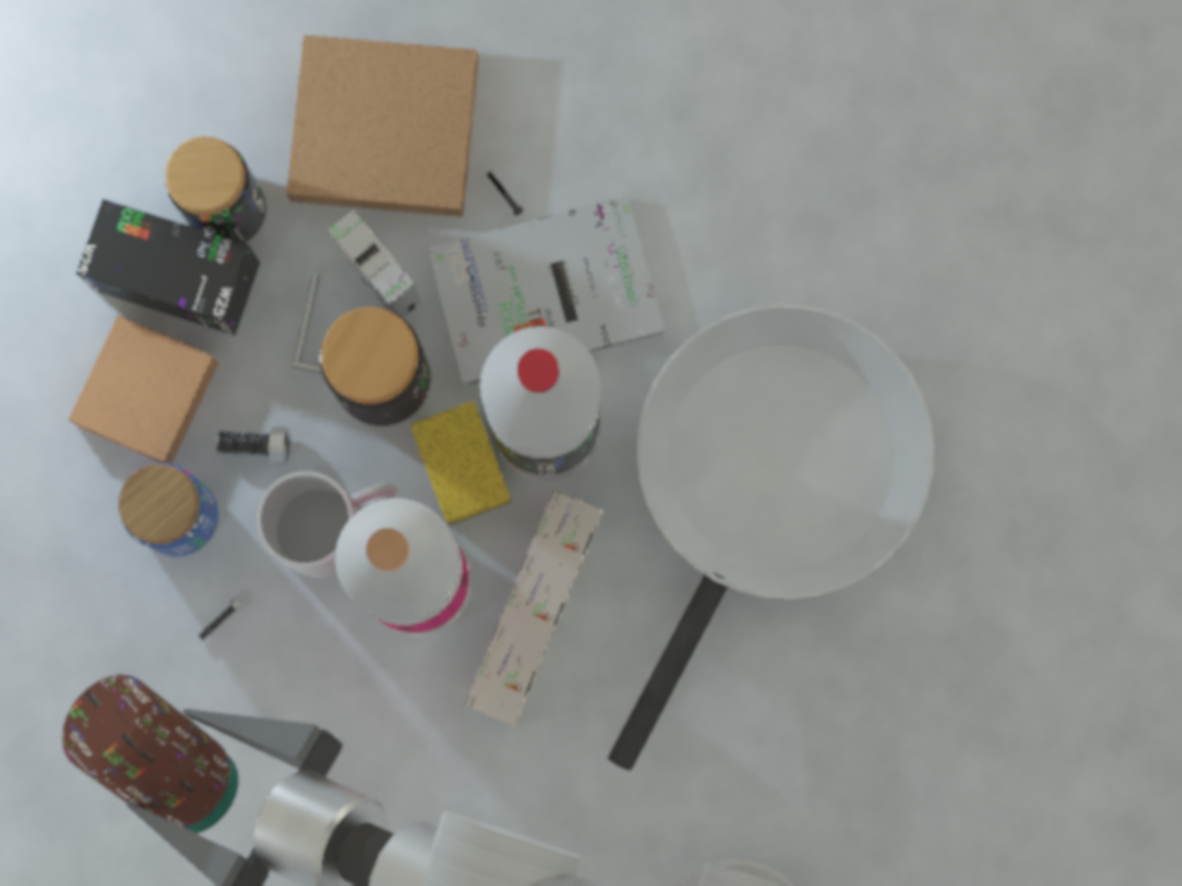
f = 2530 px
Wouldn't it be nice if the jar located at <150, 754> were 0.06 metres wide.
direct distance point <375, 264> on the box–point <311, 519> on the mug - 0.22 metres
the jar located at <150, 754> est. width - 0.07 metres
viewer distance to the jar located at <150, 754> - 1.72 metres
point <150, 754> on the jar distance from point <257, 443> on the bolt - 0.4 metres
